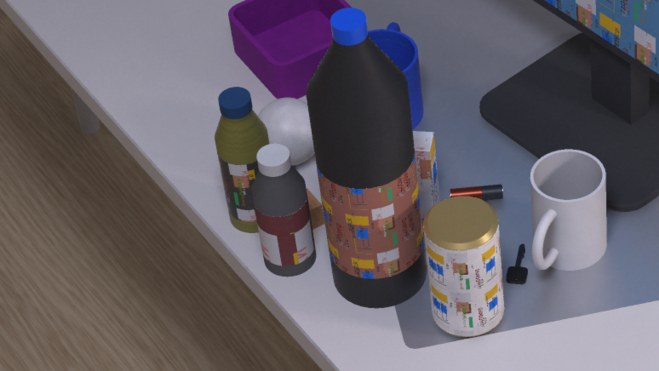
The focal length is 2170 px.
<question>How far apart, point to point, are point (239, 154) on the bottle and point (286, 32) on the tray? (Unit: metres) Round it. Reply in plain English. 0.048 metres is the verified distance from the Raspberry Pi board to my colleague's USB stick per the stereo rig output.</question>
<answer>My estimate is 0.3 metres.</answer>
